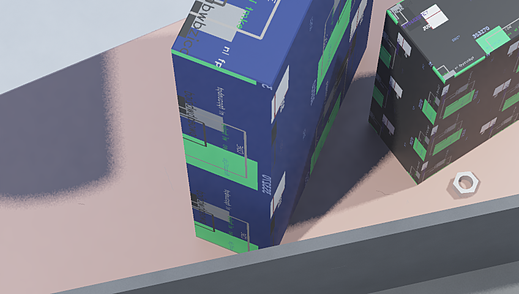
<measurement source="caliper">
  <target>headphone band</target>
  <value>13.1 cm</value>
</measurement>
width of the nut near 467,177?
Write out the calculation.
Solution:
Distance from the camera ≈ 99.1 cm
Edge pixels: (454, 180), (475, 188)
Size in the image = √((475 - 454)² + (188 - 180)²) = 22 px
Focal length ≈ 1380 px
True size = distance from the camera · size in the image / focal length = 99.1 · 22 / 1380 = 1.6 cm
